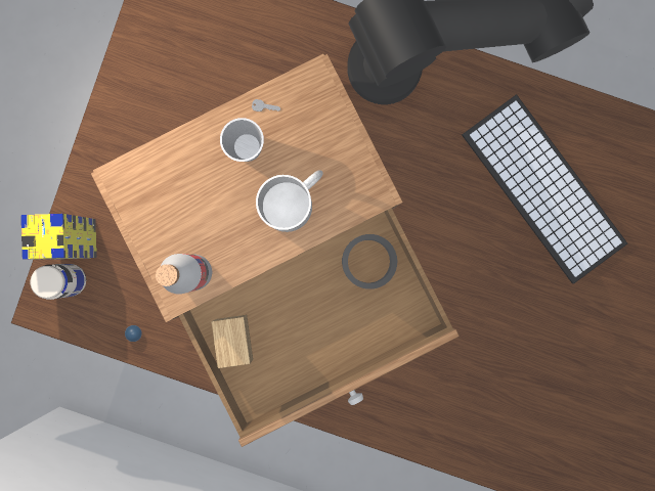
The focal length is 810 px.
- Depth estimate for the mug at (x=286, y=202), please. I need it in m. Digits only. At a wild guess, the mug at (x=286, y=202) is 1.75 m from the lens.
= 1.33
